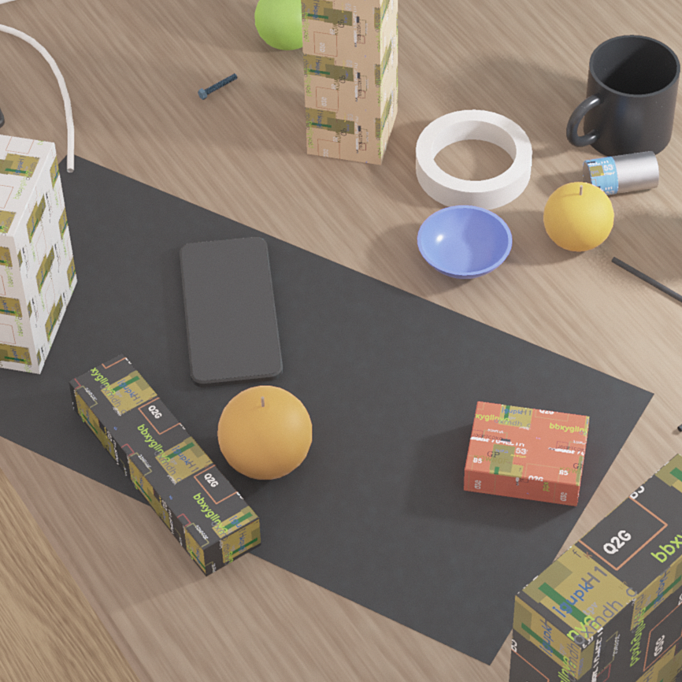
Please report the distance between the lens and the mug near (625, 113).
1.9 metres
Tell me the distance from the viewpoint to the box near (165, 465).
1.7 metres
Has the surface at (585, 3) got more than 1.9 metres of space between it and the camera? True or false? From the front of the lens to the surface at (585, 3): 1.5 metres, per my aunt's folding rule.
False
